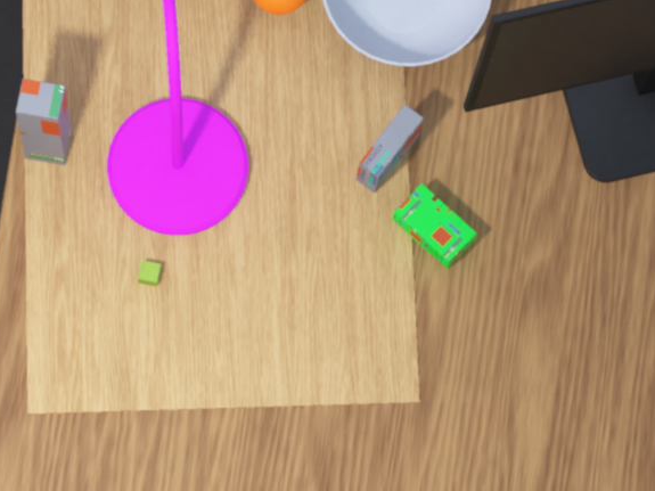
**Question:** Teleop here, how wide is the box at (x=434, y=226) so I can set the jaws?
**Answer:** About 5 centimetres

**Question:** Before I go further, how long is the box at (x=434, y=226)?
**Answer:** About 8 centimetres

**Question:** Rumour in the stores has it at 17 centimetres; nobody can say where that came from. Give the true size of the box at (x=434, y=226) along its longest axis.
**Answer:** About 8 centimetres

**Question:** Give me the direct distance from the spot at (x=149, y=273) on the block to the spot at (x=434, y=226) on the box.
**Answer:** About 32 centimetres

